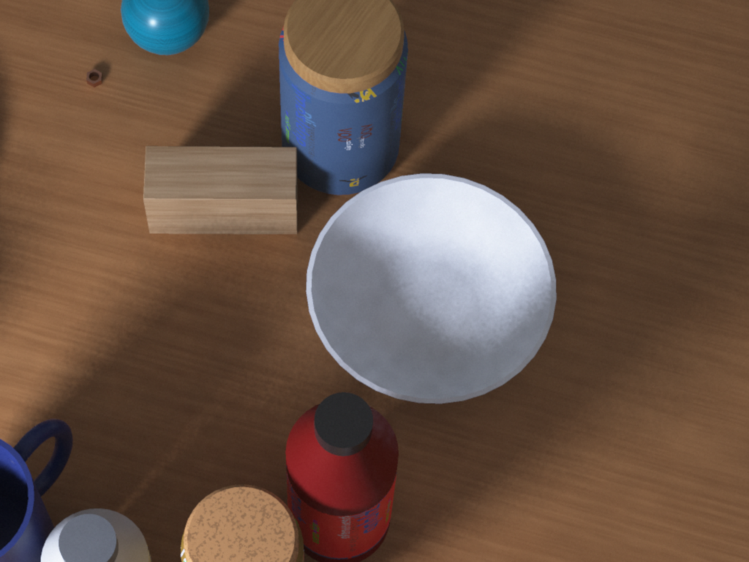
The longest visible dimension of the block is 92 mm.
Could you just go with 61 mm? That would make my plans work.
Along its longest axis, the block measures 92 mm.
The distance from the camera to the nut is 1225 mm.
